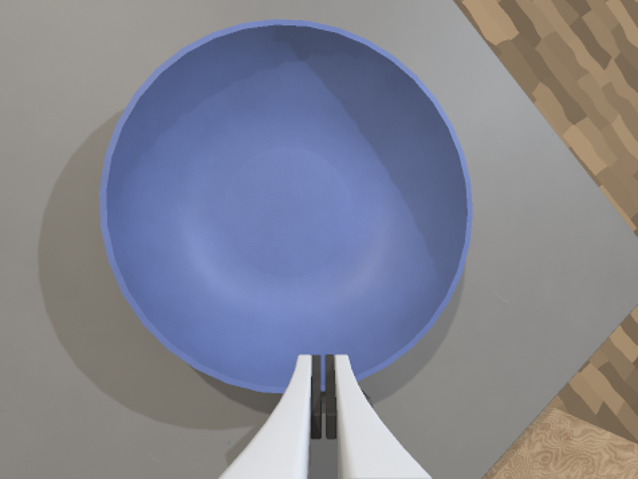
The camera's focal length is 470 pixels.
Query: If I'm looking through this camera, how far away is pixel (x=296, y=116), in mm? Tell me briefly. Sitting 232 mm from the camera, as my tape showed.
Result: The range from the camera to pixel (x=296, y=116) is 232 mm.
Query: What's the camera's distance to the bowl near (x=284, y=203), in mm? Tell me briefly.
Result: The distance from the camera to the bowl near (x=284, y=203) is 231 mm.
